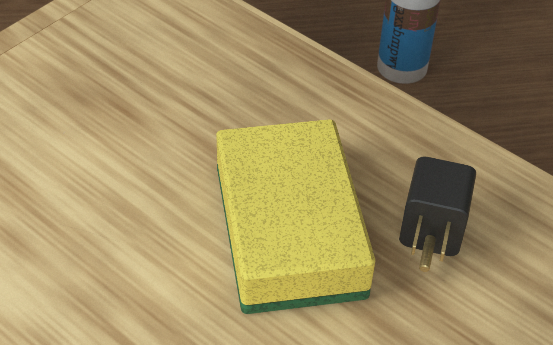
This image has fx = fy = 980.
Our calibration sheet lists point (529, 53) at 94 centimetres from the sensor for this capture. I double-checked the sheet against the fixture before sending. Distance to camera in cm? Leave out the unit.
94
